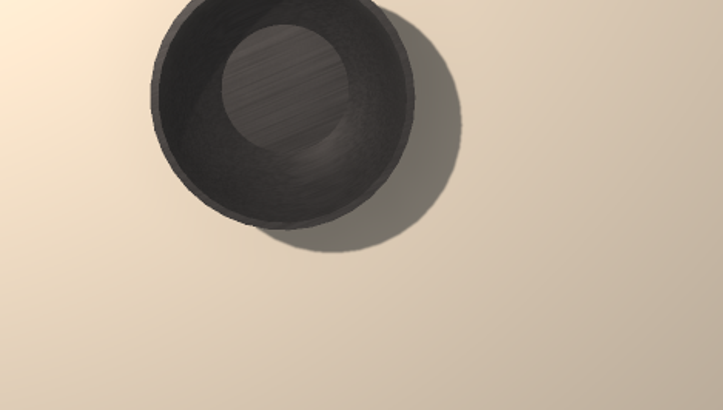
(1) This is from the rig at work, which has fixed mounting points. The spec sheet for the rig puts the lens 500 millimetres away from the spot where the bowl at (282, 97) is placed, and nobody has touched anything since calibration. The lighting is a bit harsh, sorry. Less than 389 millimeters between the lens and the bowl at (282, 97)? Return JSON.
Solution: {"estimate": false}
